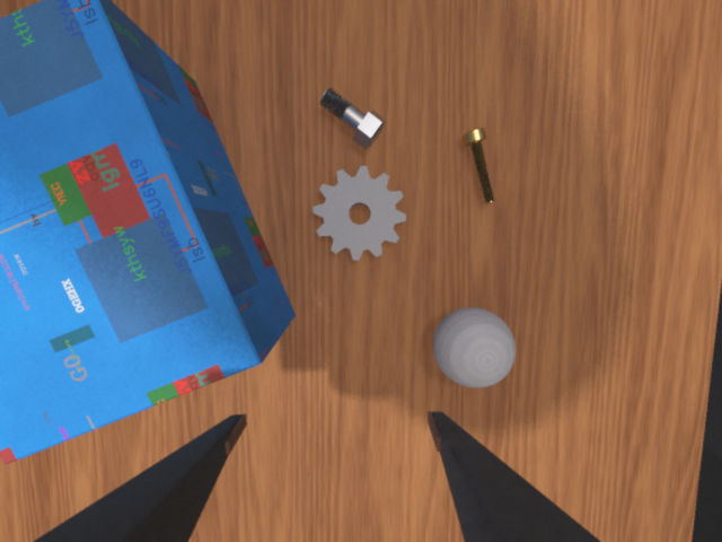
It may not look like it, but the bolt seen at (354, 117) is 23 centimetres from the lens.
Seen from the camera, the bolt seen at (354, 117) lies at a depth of 23 centimetres.
